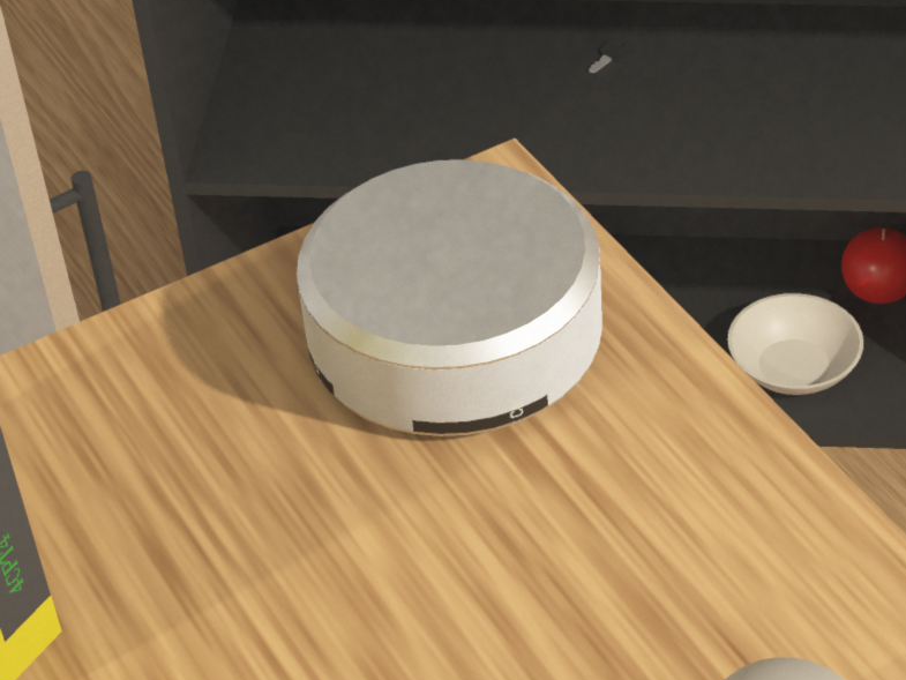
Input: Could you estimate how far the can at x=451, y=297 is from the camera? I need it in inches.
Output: 24.1
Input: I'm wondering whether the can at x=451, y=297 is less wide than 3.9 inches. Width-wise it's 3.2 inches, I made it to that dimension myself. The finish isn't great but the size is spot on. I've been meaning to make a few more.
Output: Yes
